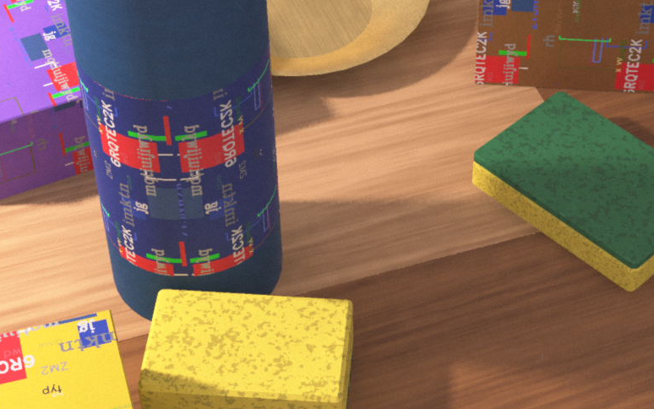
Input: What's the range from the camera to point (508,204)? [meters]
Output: Roughly 0.856 metres from the viewpoint.
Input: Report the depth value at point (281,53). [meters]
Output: The camera is 0.946 metres from point (281,53).
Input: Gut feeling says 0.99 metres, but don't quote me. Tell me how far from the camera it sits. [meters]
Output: It's about 0.946 metres away.
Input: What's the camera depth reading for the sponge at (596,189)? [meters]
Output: Close to 0.836 metres.
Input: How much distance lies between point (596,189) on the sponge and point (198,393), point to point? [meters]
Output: It comes to 0.241 metres.
